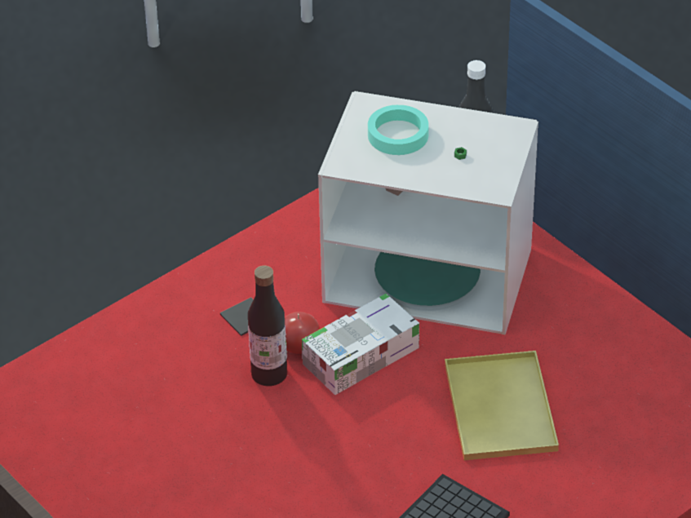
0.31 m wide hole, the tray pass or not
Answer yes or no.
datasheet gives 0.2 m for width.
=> Yes.
